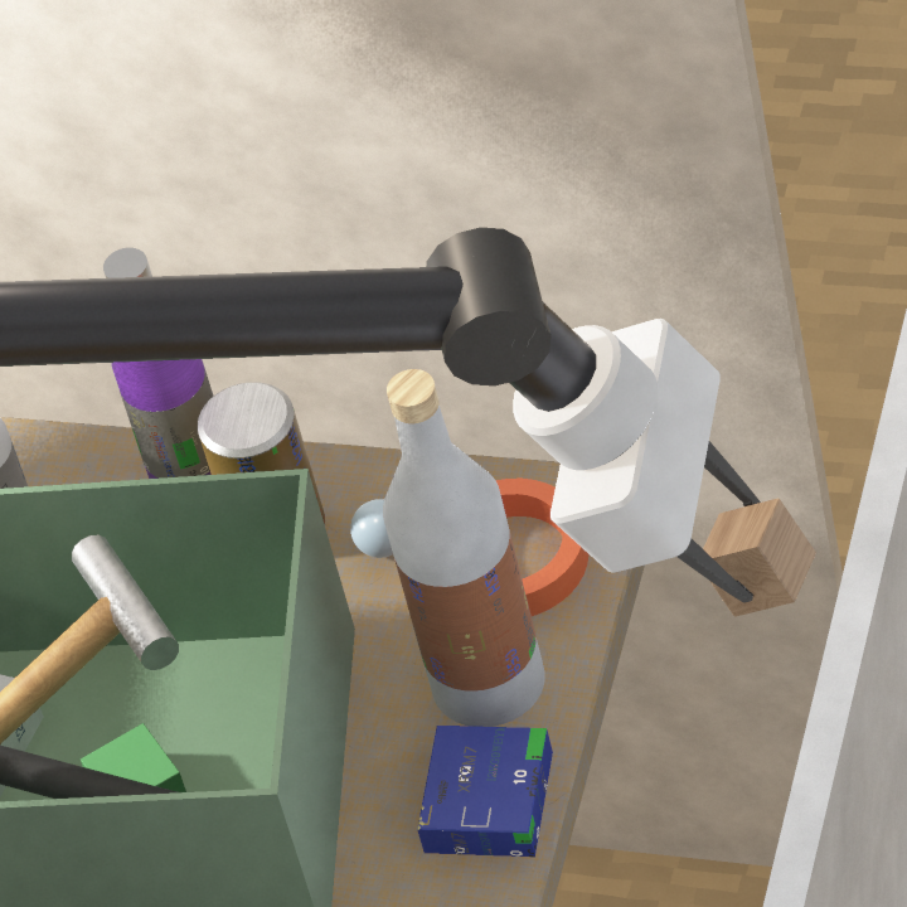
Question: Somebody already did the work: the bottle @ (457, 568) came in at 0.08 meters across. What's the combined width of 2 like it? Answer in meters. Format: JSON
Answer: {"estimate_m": 0.16}

